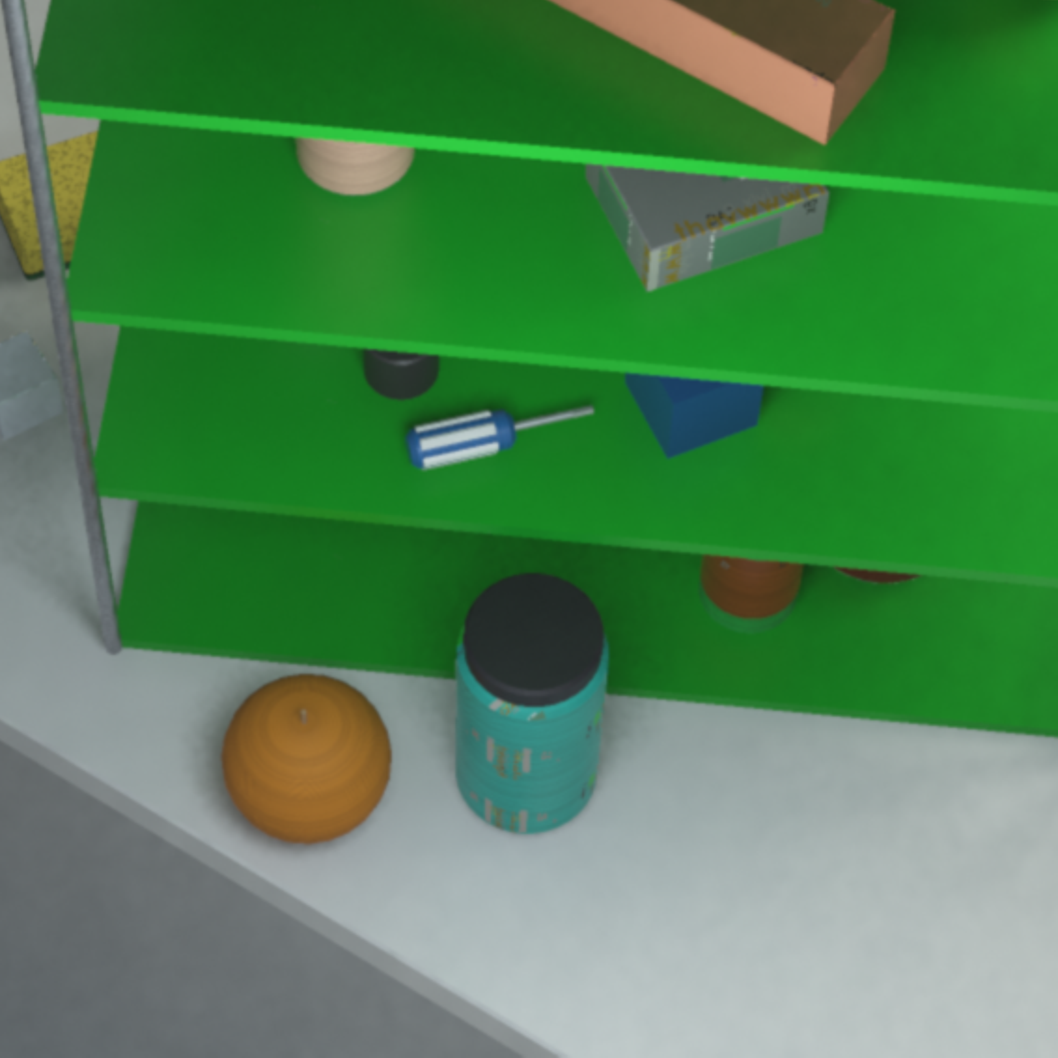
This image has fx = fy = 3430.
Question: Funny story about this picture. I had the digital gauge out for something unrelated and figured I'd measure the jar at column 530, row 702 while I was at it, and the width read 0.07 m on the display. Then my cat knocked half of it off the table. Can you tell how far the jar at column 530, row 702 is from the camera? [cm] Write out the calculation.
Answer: Actual span = 7.0 cm, as given
Endpoints: (455, 700), (603, 706)
Span in pixels = sqrt((603 - 455)^2 + (706 - 700)^2) = 148 px
Distance from the camera = focal length * actual span / span in pixels = 3430 * 7.0 / 148 = 162.2 cm
